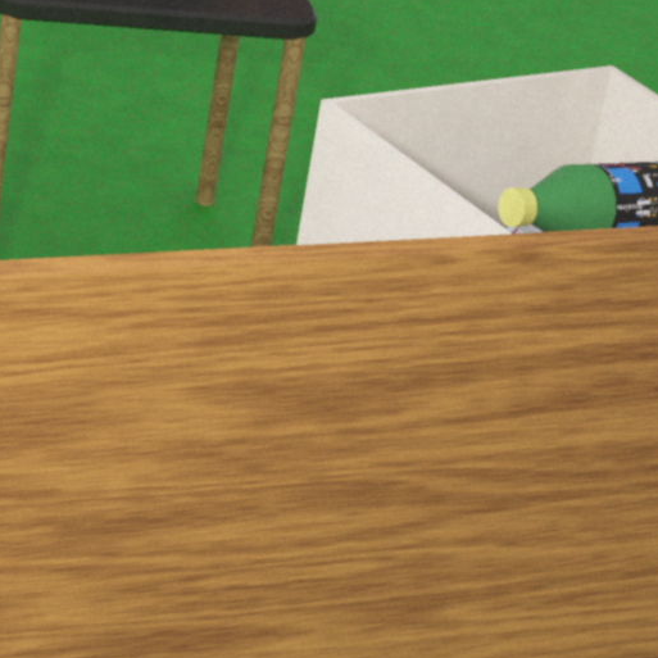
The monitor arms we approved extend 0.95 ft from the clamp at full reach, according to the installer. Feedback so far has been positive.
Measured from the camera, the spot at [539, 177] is 8.7 ft away.
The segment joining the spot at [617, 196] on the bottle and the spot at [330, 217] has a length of 0.8 ft.
